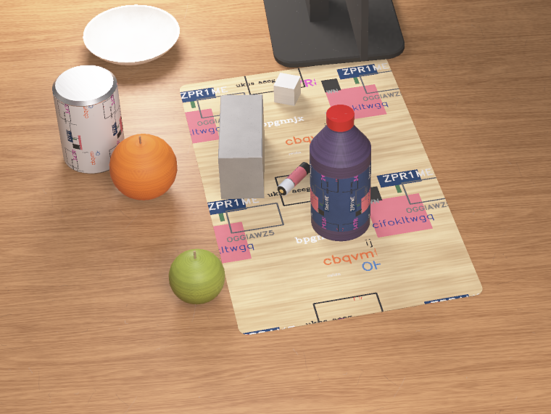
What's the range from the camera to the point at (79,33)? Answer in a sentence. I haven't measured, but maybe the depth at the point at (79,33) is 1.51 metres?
The z-distance from the camera to the point at (79,33) is 1.99 metres.
